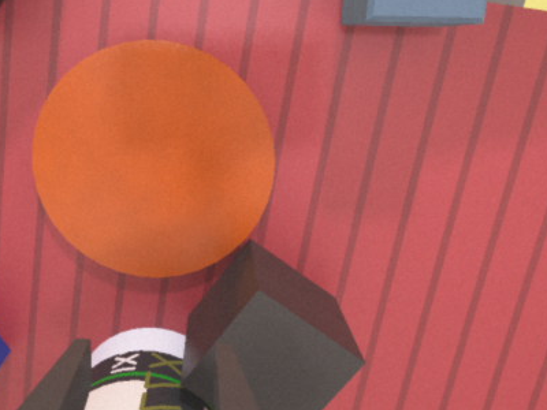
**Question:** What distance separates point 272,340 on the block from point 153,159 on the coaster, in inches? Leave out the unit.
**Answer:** 2.8

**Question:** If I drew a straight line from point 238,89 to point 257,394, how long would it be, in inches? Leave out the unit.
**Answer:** 3.9

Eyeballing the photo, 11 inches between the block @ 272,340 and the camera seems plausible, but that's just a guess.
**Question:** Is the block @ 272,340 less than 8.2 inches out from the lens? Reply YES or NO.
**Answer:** YES.

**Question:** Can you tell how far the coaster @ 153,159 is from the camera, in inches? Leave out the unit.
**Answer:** 6.9

